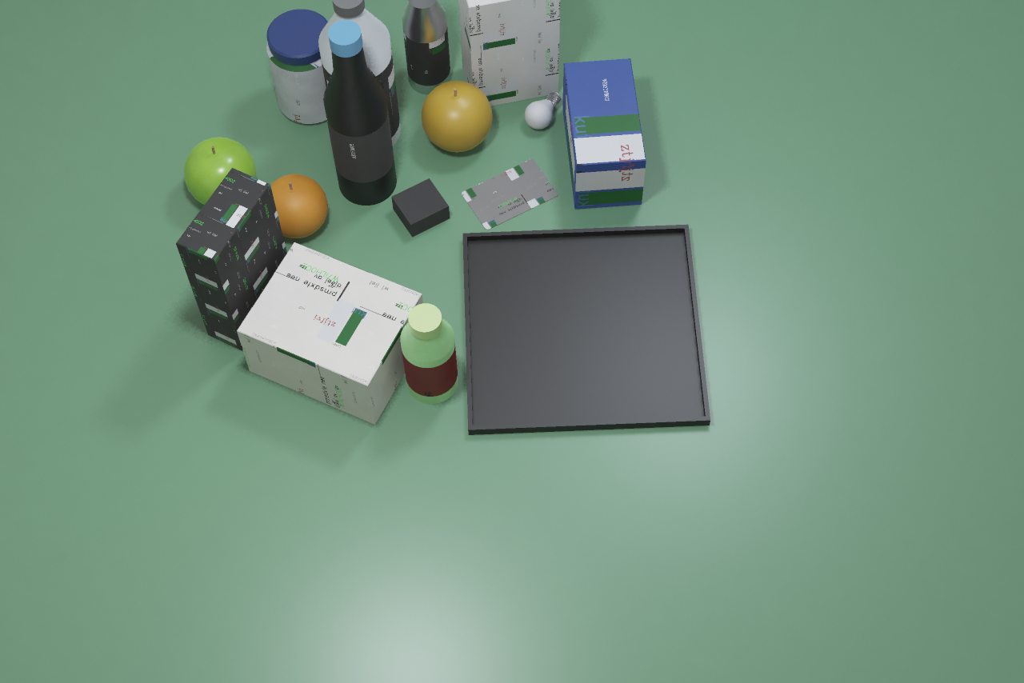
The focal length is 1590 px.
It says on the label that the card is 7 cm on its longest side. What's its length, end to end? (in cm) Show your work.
Actual size ≈ 7.0 cm, as given
So the length is 7.0 cm.
